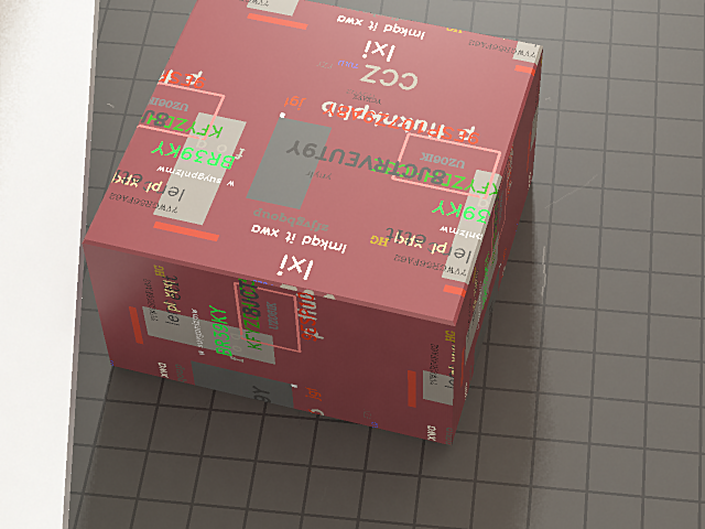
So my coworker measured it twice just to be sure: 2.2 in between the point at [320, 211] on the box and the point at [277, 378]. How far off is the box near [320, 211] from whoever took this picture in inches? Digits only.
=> 20.5
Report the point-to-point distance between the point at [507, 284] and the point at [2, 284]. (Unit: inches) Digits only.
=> 6.2
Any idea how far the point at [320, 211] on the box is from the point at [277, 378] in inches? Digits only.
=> 2.2
